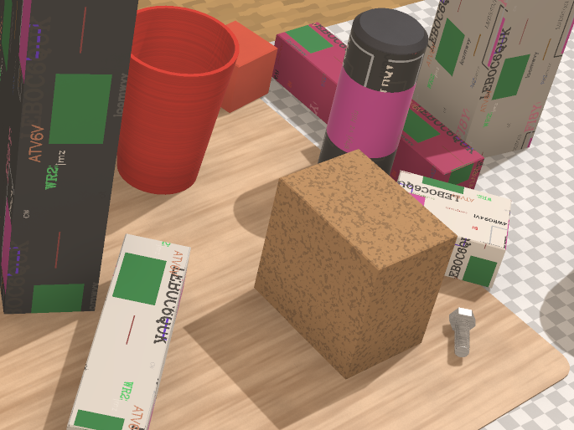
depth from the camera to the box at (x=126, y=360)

35 inches

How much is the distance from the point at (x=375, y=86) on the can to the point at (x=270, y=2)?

72 inches

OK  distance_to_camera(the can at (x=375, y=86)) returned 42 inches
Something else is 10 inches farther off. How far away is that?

52 inches

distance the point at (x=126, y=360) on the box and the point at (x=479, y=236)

11 inches

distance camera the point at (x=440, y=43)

47 inches

